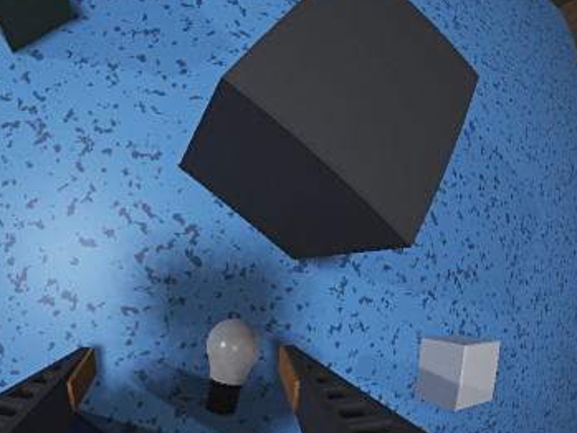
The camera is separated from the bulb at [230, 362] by 5.2 inches.
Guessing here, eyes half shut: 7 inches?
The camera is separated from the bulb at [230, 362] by 5.2 inches.
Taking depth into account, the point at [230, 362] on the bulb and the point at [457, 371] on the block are 4.8 inches apart.
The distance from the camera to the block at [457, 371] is 6.7 inches.
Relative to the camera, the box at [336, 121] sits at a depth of 3.8 inches.
